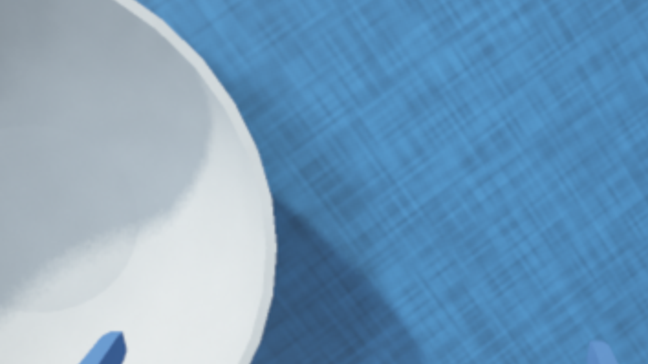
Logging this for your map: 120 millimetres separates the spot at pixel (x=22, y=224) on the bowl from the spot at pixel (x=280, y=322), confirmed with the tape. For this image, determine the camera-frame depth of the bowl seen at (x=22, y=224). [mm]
313 millimetres
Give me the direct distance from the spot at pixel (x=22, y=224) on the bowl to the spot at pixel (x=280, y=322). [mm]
120 millimetres
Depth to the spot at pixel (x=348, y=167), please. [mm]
323 millimetres
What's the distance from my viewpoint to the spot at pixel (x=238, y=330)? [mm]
269 millimetres
